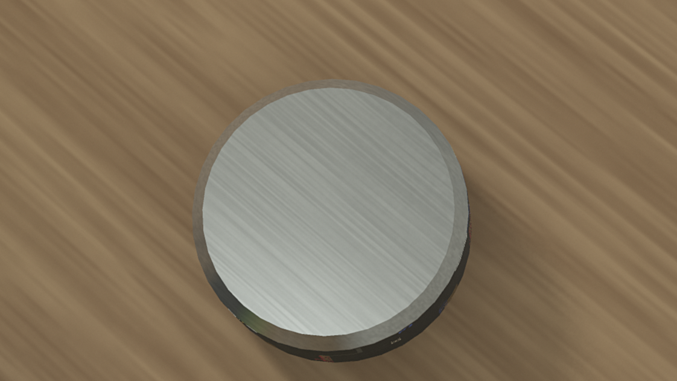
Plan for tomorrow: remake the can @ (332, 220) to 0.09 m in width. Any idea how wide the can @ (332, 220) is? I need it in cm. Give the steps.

Distance from the camera ≈ 54.6 cm
Edge pixels: (234, 119), (434, 319)
Apparent size = √((434 - 234)² + (319 - 119)²) = 283 px
Focal length ≈ 1770 px
Real size = distance from the camera × apparent size / focal length = 54.6 × 283 / 1770 = 8.7 cm
